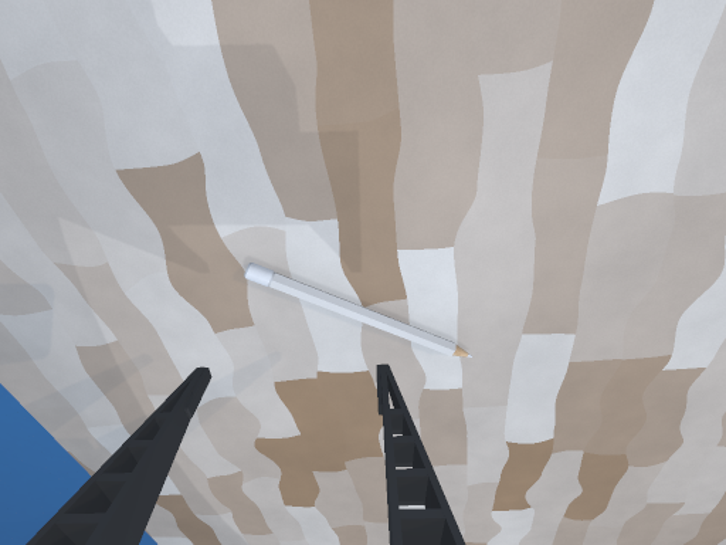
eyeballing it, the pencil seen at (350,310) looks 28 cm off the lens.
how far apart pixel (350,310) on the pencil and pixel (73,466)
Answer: They're about 245.8 cm apart.
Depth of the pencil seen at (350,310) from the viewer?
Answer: The depth is 18.3 cm.
